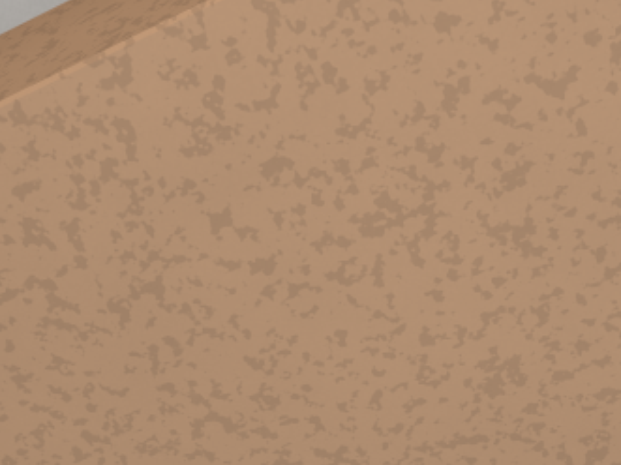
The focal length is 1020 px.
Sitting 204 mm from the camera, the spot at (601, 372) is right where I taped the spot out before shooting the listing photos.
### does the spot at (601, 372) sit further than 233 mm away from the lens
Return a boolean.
False

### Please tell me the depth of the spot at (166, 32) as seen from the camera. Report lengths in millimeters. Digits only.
167

